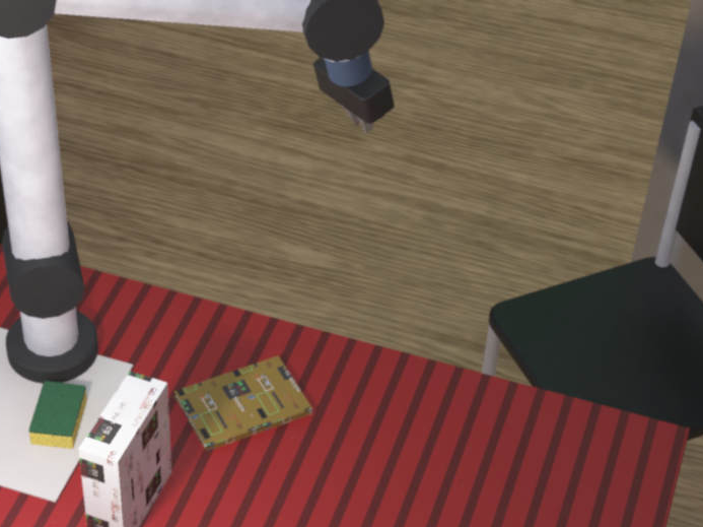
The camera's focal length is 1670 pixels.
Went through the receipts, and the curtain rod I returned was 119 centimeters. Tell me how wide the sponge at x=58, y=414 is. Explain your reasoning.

Distance: about 251.7 cm
Opposite edges: (35, 408), (80, 421)
Size in the image = sqrt((80 - 35)^2 + (421 - 408)^2) = 47 px
Physical size = distance * size in the image / focal length = 251.7 * 47 / 1670 = 7.1 cm
